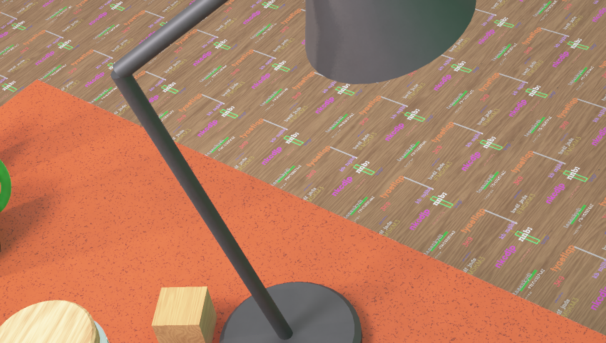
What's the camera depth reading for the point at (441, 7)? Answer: 60 centimetres
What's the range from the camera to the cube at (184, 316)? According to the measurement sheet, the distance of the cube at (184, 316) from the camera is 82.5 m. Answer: That 82.5 m doesn't fit this picture. I'd estimate 82.5 centimetres.
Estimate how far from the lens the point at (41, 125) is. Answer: 110.3 centimetres
